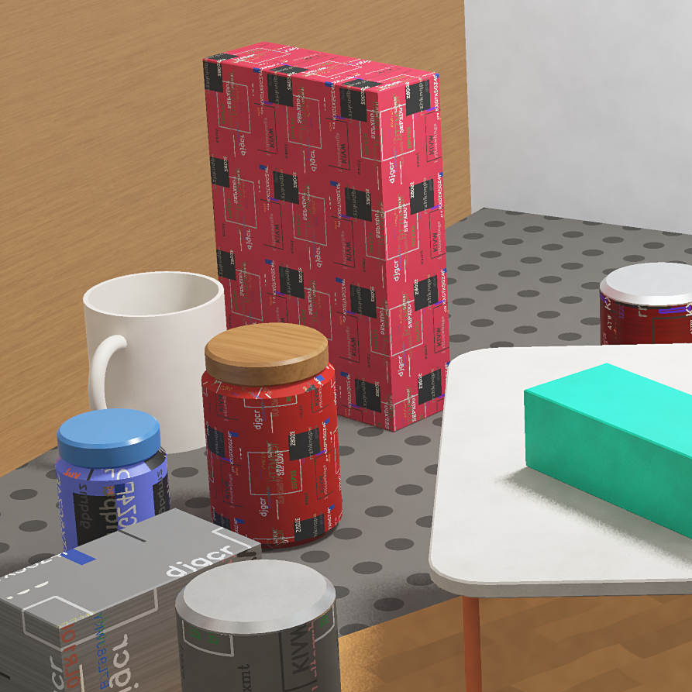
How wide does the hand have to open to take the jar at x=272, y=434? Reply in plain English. Maybe 0.077 m.
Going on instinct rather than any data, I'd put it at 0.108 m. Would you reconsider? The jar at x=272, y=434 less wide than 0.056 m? no
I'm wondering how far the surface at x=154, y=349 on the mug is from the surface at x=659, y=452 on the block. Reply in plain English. Roughly 0.532 m in a straight line.
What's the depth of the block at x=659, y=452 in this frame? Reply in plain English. It's roughly 1.147 m from the lens.
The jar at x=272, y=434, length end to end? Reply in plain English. I'd put the jar at x=272, y=434 at 0.133 m.
